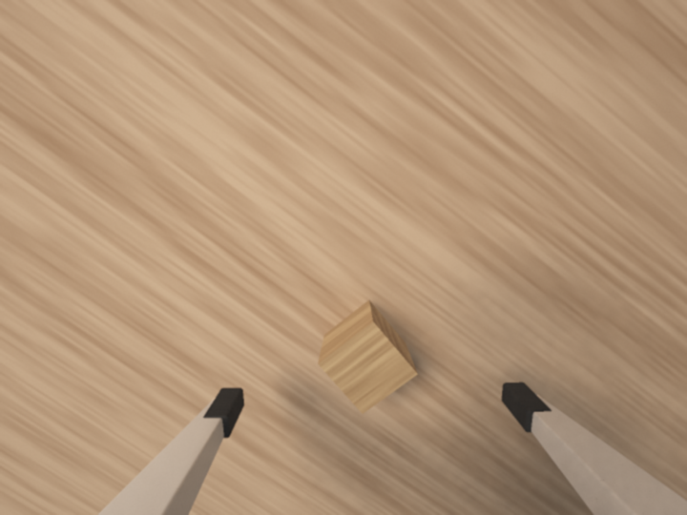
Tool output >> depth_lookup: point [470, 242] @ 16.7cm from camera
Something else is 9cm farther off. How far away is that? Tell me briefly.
That comes to 25.7cm.

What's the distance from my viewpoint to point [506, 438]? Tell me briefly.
The depth is 18.6cm.

